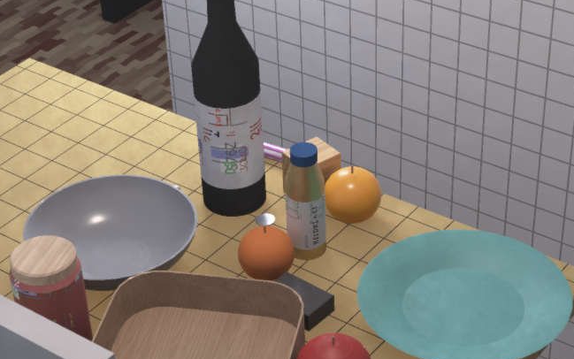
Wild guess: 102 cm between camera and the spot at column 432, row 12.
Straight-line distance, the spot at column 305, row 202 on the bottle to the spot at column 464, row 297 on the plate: 20 cm.
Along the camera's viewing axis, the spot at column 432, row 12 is 186 cm out.
